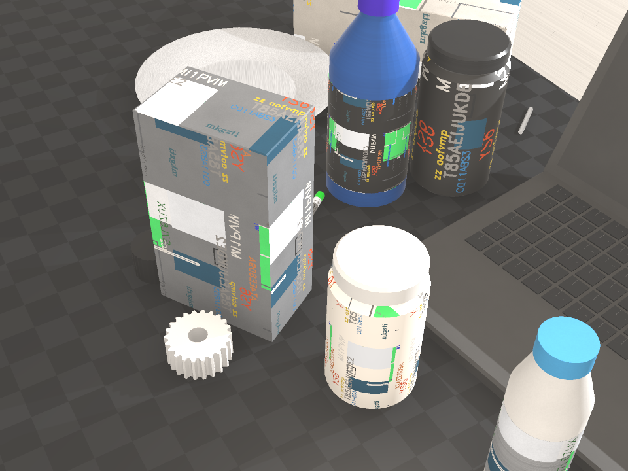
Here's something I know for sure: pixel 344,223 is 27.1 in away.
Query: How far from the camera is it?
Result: 27.1 in
